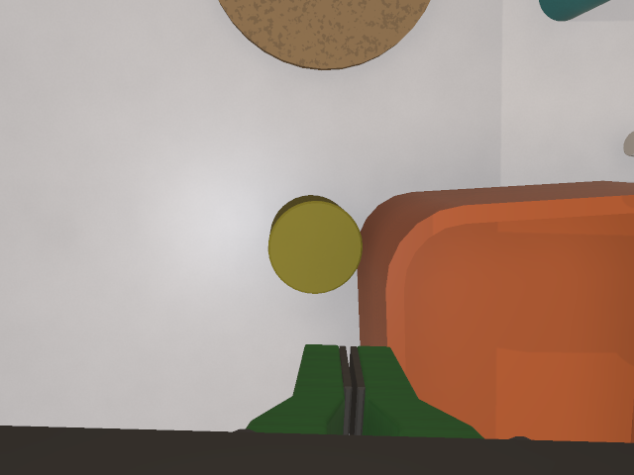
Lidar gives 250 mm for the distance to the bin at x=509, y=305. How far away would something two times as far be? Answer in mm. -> 500 mm
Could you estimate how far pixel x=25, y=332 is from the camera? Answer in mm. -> approx. 236 mm
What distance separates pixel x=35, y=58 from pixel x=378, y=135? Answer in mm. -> approx. 166 mm
